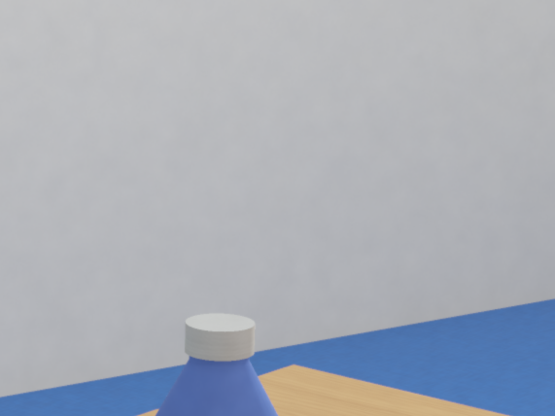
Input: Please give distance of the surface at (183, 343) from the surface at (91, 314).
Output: around 0.19 m
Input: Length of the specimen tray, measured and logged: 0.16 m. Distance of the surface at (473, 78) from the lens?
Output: around 5.55 m
